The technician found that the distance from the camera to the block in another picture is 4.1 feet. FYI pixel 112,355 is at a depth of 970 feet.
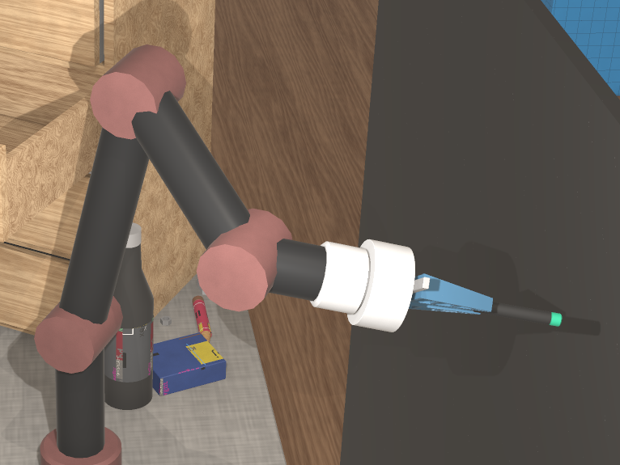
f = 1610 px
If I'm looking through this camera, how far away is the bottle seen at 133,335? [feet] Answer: 6.1 feet
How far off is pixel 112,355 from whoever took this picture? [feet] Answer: 970 feet can't be right. It looks like about 6.2 feet.
